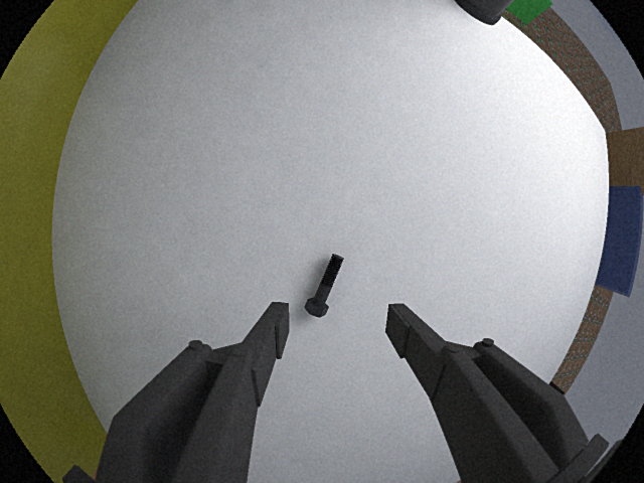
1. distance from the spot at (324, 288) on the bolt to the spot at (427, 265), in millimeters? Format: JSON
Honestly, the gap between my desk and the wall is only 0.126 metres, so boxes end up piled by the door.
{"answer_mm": 106}
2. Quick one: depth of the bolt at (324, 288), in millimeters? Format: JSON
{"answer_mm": 194}
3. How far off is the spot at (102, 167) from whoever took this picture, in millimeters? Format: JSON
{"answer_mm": 189}
